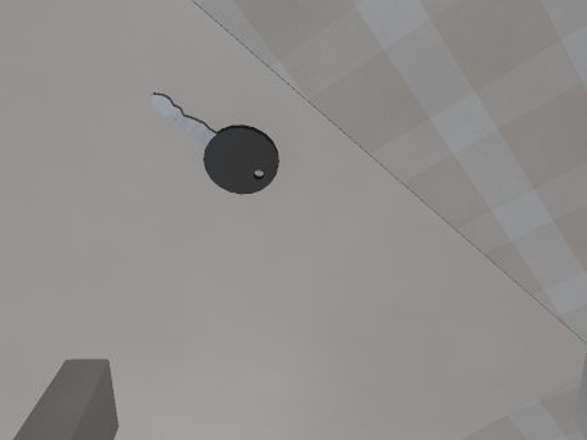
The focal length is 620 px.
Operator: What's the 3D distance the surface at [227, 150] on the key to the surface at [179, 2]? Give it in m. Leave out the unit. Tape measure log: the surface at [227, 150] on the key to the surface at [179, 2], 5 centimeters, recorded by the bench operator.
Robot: 0.05
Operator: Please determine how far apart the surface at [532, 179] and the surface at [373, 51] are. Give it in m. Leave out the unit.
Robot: 0.073
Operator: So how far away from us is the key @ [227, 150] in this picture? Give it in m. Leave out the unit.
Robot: 0.208
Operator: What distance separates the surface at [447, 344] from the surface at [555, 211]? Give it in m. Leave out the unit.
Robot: 0.073
